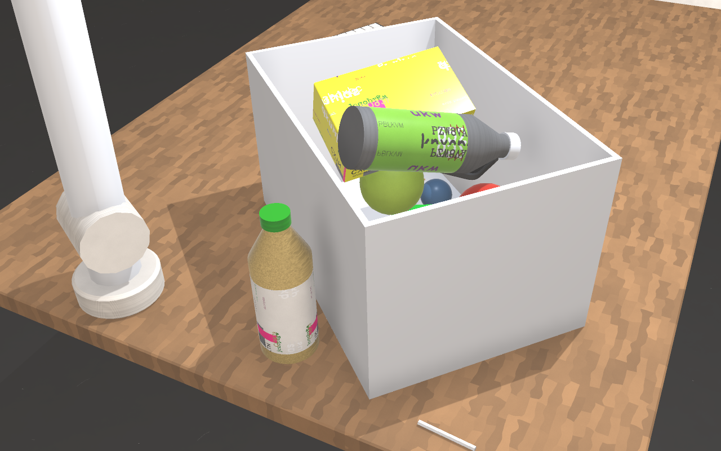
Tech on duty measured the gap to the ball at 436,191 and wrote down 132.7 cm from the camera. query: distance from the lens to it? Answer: 132.7 cm
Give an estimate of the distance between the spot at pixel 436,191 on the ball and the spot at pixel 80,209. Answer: 59.9 cm
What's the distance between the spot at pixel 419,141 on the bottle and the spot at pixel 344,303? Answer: 24.4 cm
